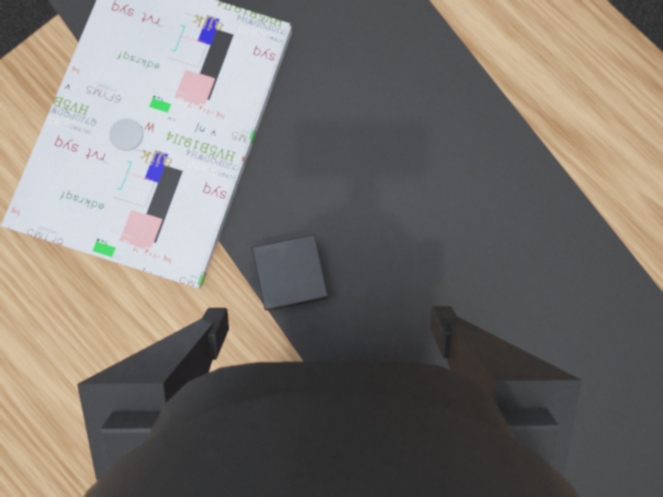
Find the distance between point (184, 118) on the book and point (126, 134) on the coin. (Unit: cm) 3.6
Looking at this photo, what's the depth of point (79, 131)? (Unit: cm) 28.9
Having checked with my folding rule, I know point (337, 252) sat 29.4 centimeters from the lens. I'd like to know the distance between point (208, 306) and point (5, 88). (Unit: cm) 19.1
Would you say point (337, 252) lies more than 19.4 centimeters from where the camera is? yes
